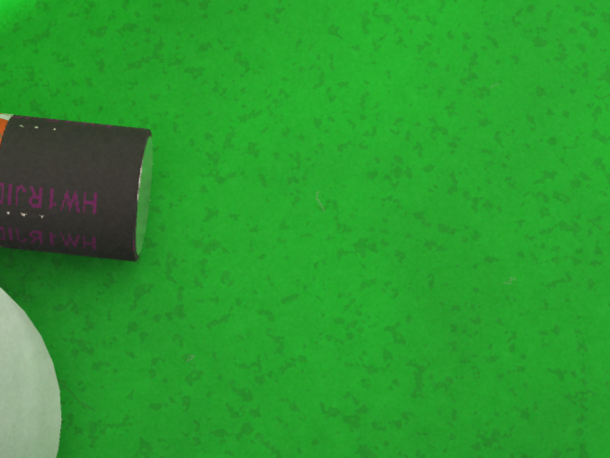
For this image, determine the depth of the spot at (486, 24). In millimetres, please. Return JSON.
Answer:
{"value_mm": 260}
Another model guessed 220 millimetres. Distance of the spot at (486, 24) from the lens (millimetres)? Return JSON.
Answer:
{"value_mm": 260}
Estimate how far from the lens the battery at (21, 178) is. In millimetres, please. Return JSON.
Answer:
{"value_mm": 220}
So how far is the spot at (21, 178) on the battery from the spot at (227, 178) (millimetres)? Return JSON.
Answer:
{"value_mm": 46}
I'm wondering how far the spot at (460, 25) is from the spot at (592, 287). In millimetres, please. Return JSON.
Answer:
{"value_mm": 62}
